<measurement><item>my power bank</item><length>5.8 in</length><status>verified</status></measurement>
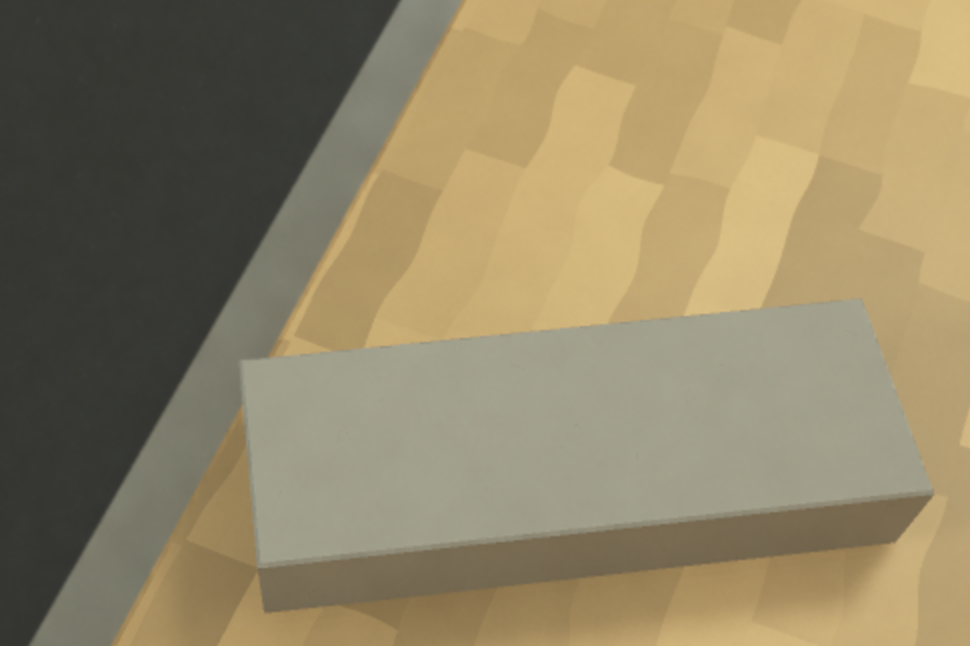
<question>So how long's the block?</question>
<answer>Looks like 6.6 in.</answer>
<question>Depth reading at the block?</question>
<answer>13.6 in, roughly.</answer>
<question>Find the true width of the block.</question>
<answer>I'd say 2.5 in.</answer>
